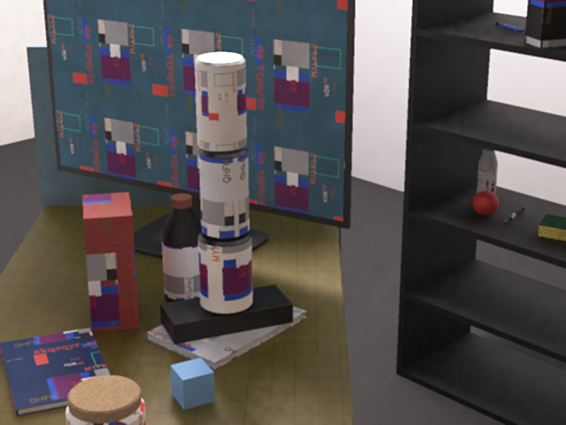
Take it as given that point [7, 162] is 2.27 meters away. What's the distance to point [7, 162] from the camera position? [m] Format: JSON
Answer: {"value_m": 2.27}
